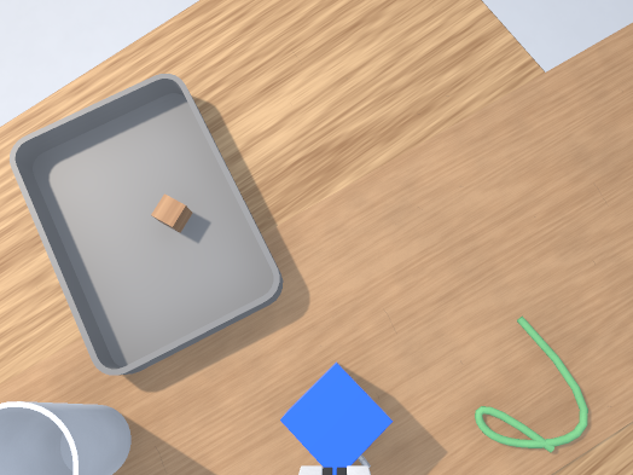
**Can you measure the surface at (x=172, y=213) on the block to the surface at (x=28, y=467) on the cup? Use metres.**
0.198

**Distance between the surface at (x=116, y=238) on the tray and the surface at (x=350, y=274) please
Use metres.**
0.189

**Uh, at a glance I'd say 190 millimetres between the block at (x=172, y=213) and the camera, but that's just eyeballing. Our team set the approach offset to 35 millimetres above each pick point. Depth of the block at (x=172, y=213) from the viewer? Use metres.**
0.405

